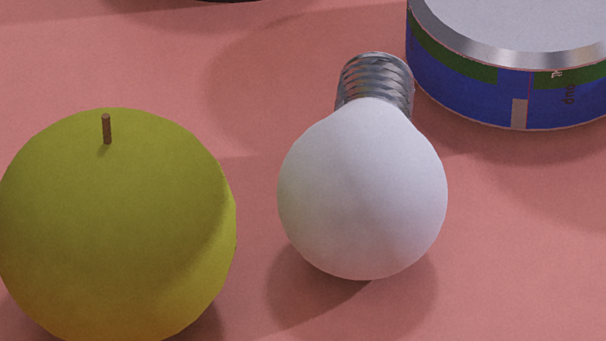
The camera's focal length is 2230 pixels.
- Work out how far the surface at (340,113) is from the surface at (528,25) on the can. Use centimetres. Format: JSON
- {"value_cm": 9.1}
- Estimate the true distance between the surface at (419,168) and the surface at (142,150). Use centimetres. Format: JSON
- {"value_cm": 8.8}
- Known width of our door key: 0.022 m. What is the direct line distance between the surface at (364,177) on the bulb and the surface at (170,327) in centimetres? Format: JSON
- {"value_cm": 7.4}
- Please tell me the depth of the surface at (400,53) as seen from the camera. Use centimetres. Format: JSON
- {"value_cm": 80.1}
